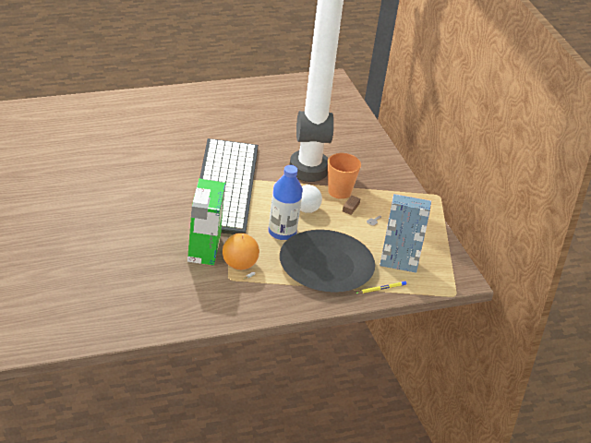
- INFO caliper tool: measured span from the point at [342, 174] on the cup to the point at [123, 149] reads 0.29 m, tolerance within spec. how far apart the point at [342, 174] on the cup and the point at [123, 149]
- 0.29 m.
